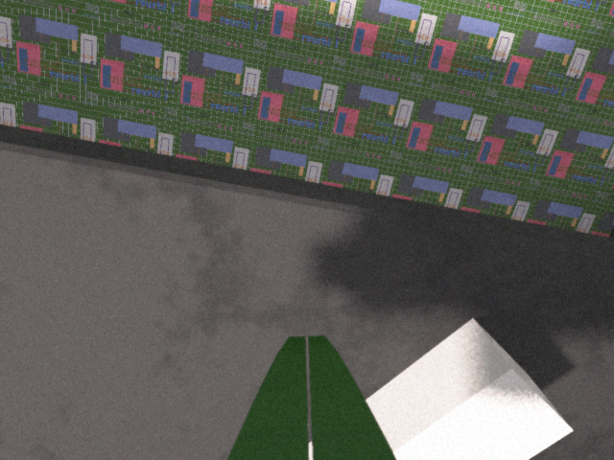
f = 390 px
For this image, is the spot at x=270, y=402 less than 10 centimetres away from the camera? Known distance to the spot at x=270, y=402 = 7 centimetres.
yep
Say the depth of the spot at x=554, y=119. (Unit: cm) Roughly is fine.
67 centimetres
